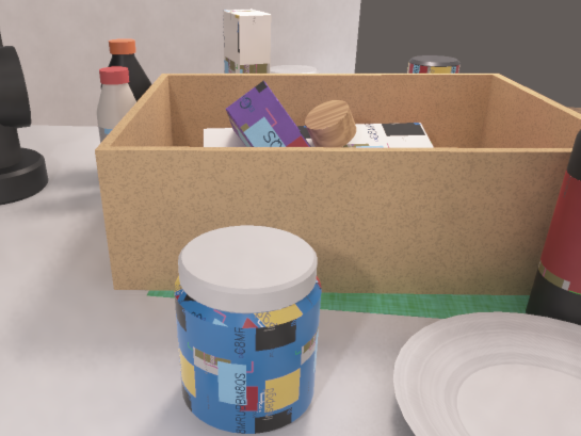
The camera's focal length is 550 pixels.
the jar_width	0.078 metres.
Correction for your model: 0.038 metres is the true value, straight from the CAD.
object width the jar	0.038 metres.
